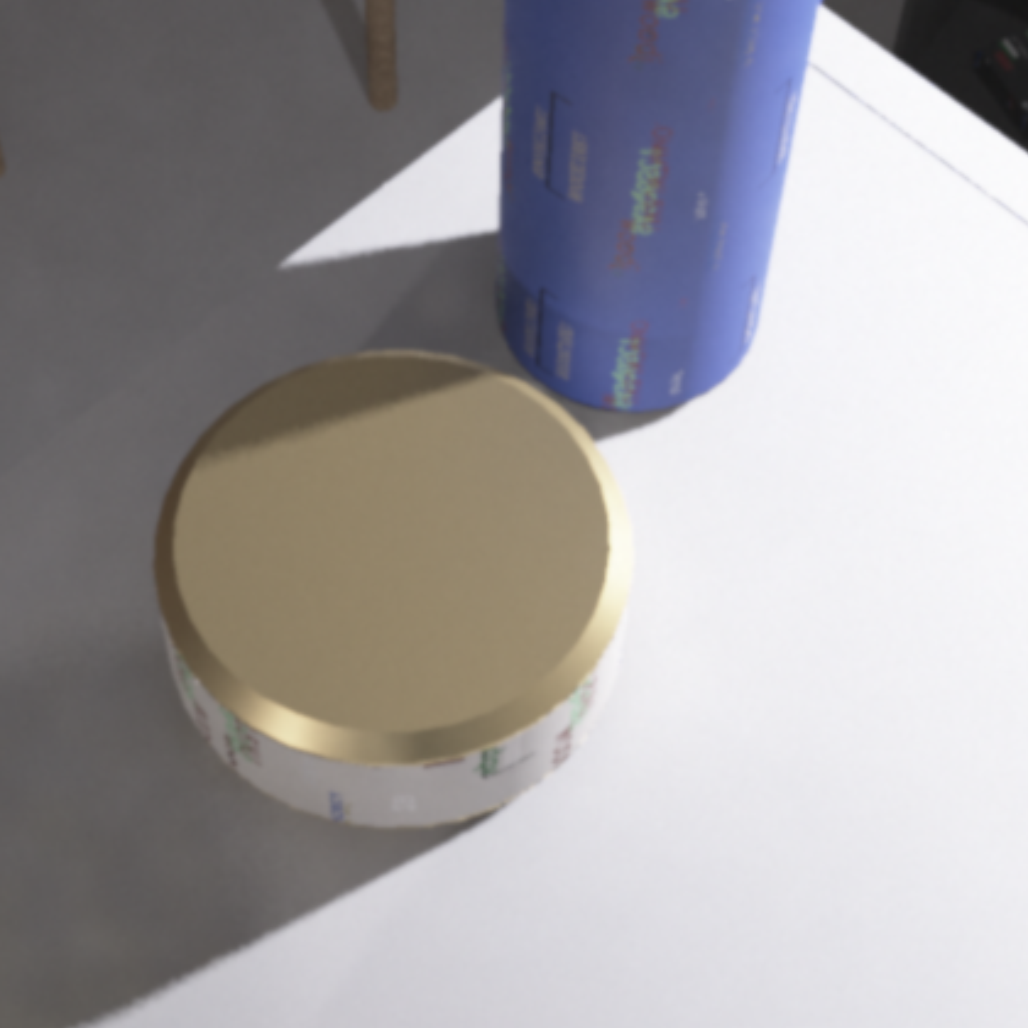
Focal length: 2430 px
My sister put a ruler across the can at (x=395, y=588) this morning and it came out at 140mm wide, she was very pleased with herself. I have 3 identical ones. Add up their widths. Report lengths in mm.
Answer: 420mm
